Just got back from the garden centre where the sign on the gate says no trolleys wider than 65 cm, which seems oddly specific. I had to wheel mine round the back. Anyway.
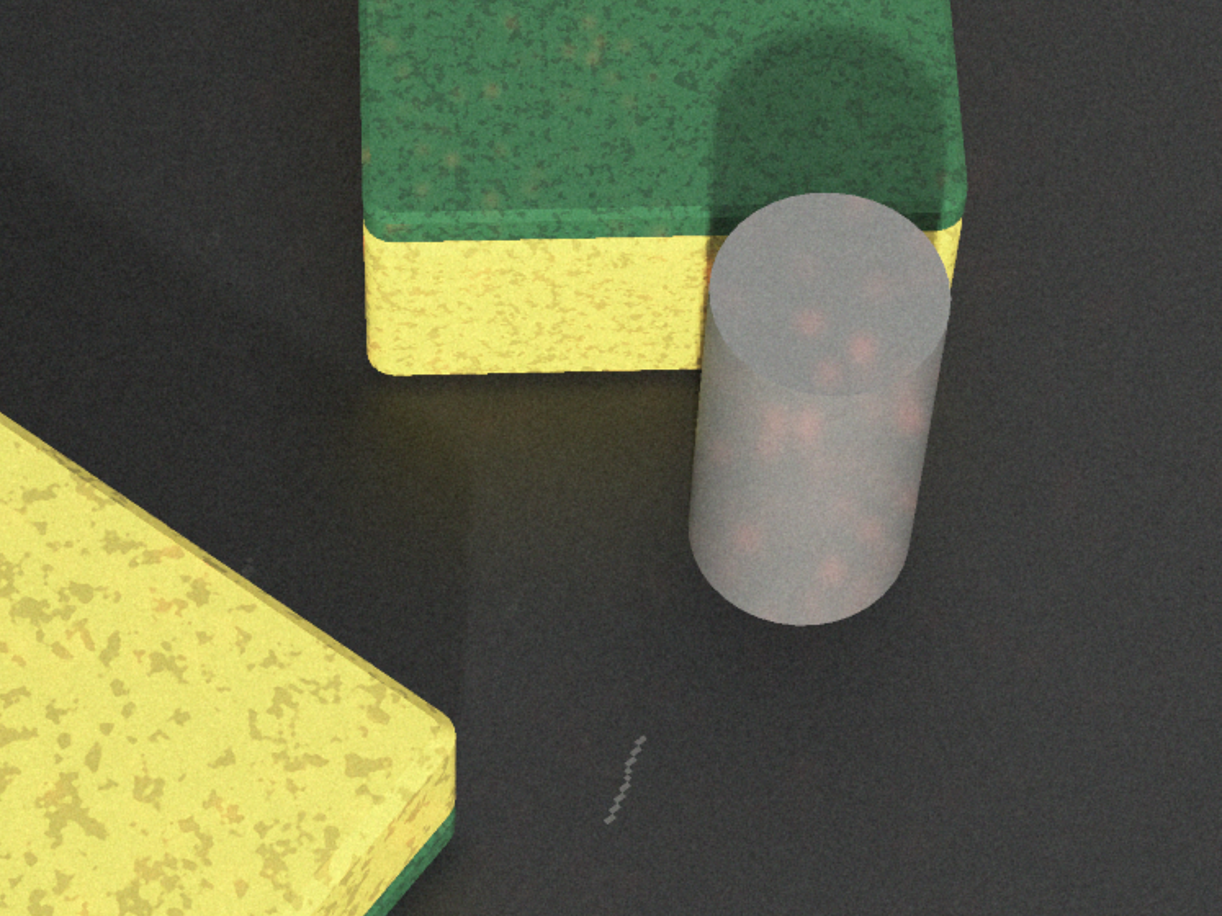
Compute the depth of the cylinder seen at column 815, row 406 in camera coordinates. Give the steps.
Actual span ≈ 2.6 cm
Edge pixels: (701, 390), (929, 428)
Span in pixels = √((929 - 701)² + (428 - 390)²) = 231 px
Focal length ≈ 4690 px
Depth = focal length · actual span / span in pixels = 4690 · 2.6 / 231 = 52.8 cm
